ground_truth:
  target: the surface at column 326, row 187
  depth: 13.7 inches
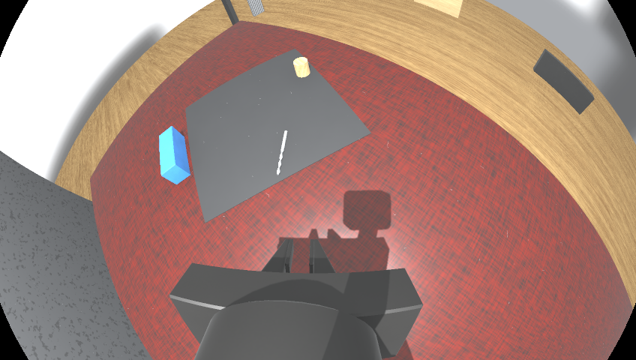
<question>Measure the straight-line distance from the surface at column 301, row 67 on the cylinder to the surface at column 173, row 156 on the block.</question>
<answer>Roughly 13.2 inches</answer>
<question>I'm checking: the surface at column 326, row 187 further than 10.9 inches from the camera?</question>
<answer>Yes</answer>
